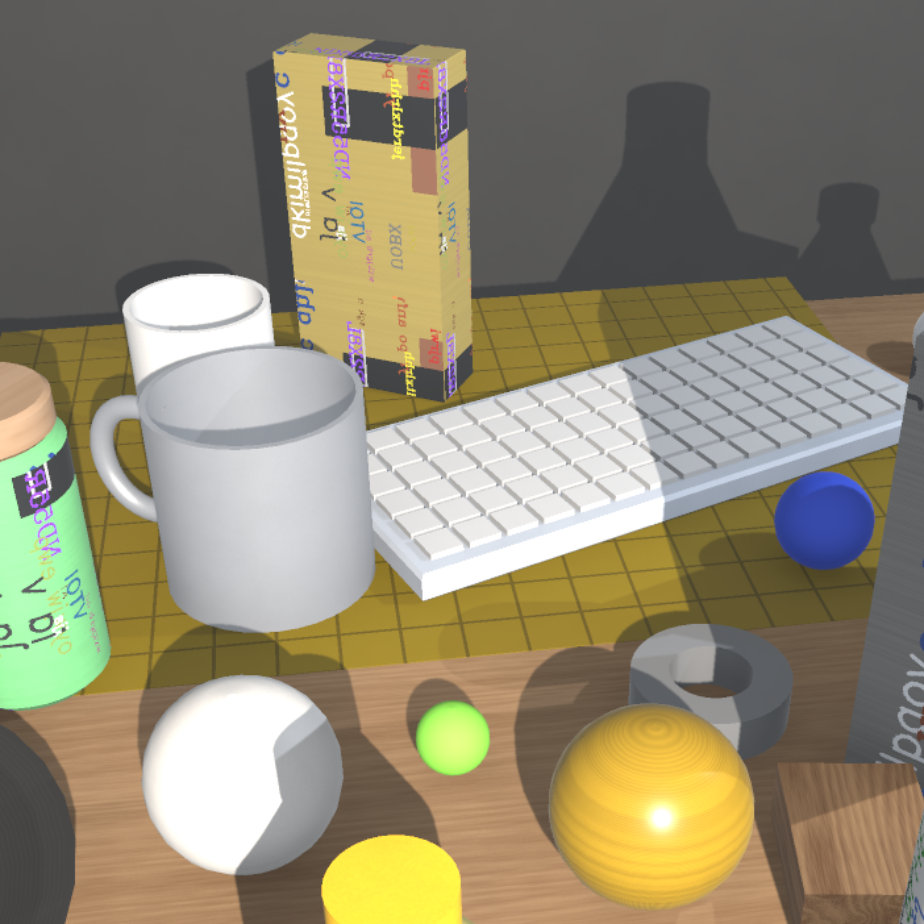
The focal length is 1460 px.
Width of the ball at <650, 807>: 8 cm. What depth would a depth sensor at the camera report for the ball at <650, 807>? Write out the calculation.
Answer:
Real span = 8.0 cm (your figure)
Opposite edges: (549, 806), (753, 806)
Span in pixels = 753 - 549 = 204 px
Distance from the camera = focal length × real span / span in pixels = 1460 × 8.0 / 204 = 57.3 cm
